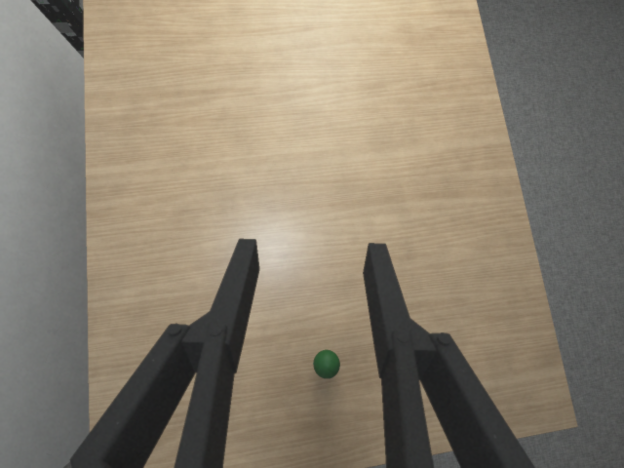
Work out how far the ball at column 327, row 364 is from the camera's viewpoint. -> Looks like 424 mm.
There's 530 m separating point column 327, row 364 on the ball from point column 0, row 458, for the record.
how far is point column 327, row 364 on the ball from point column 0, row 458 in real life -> It looks closer to 526 mm, so I'd double-check that 530 m.
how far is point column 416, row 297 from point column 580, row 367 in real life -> 1364 mm or so.
